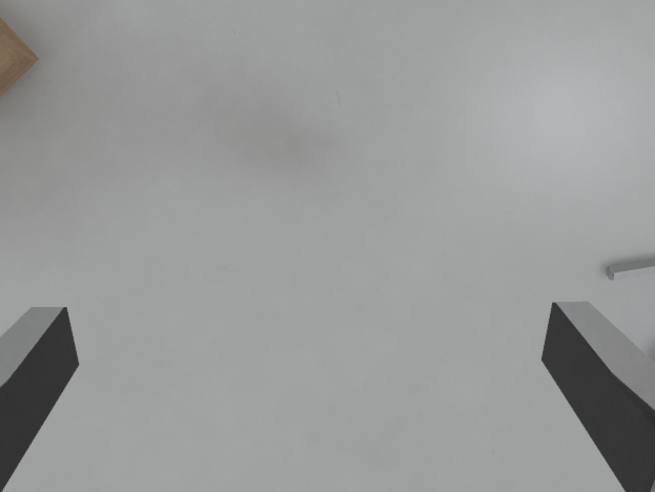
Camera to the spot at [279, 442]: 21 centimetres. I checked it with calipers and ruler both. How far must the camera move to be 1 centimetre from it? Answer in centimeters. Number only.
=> 20
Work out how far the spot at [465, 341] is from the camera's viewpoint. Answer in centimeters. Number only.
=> 19.6
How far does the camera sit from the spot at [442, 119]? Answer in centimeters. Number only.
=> 16.5
